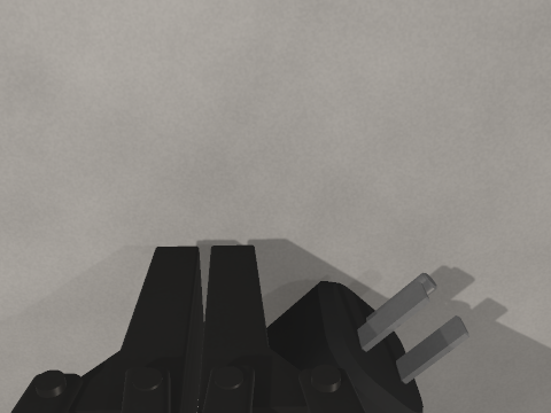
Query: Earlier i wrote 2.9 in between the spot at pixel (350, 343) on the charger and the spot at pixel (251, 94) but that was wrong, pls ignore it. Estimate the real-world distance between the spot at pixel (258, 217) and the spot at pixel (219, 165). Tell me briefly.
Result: The distance is about 0.6 in.
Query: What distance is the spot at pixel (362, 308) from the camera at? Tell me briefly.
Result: The camera is 5.9 in from the spot at pixel (362, 308).
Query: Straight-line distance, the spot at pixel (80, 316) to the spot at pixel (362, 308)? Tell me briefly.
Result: Roughly 2.8 in.
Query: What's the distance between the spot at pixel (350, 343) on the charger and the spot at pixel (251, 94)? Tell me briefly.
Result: Looks like 2.2 in.
